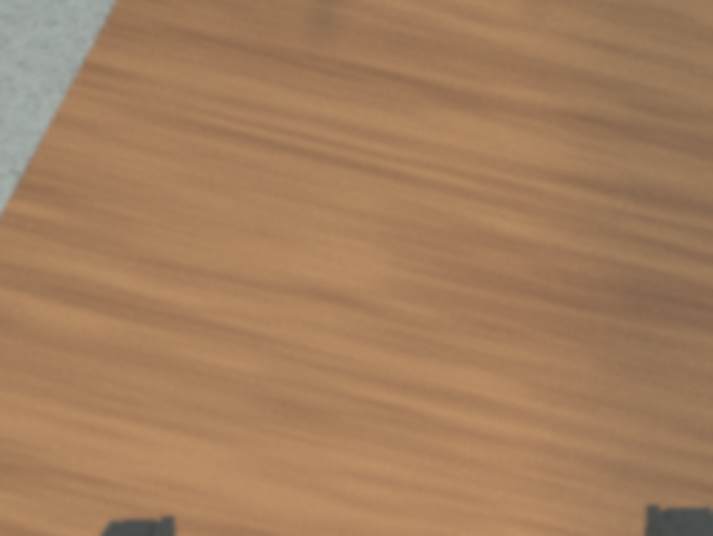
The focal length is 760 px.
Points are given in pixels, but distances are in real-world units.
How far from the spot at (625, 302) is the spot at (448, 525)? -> Approximately 108 mm
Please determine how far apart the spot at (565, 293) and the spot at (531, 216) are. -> Approximately 35 mm
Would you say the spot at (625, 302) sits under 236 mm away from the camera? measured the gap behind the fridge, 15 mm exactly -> No
